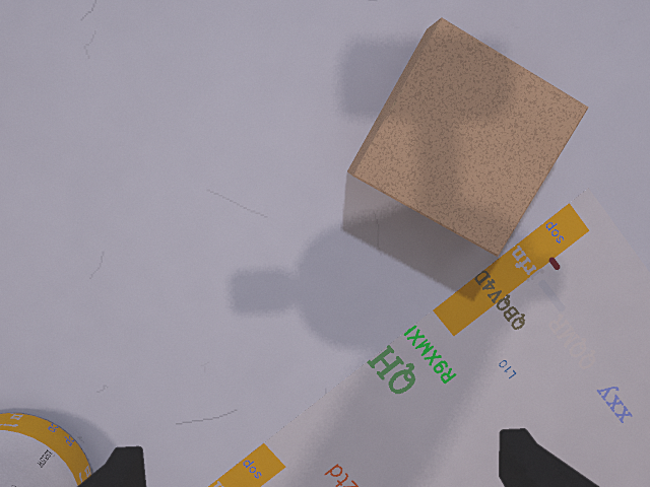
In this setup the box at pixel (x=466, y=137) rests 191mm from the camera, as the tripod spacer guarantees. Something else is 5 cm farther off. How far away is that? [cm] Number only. 24.1
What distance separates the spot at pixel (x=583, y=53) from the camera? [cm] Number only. 21.1
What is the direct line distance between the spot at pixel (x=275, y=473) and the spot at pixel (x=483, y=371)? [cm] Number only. 8.8
